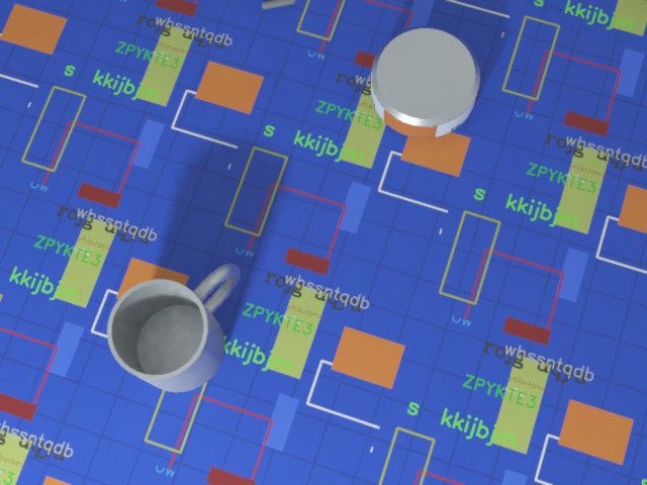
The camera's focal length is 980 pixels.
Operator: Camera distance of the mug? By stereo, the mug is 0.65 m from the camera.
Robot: 0.65 m
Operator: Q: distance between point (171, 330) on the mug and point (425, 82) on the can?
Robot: 0.237 m
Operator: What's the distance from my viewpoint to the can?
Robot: 0.659 m
